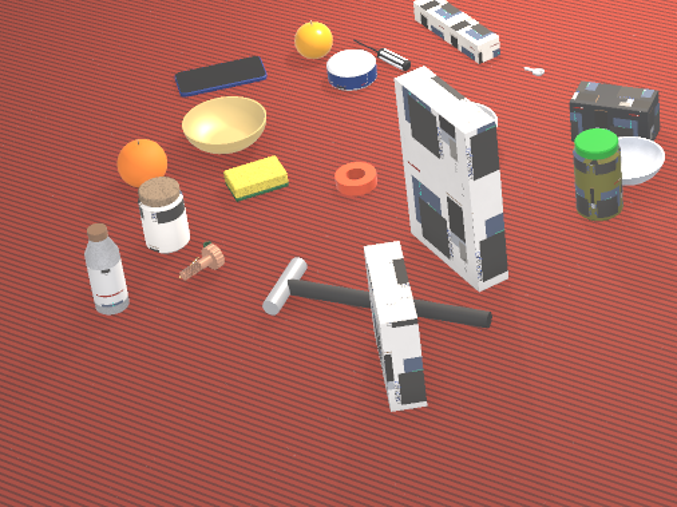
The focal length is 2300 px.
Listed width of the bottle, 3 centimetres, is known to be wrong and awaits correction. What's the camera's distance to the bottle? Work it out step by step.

Physical span ≈ 4.8 cm
Edge pixels: (89, 272), (120, 265)
Apparent span = √((120 - 89)² + (272 - 265)²) = 32 px
Distance from the camera = focal length · physical span / apparent span = 2300 · 4.8 / 32 = 345.0 cm
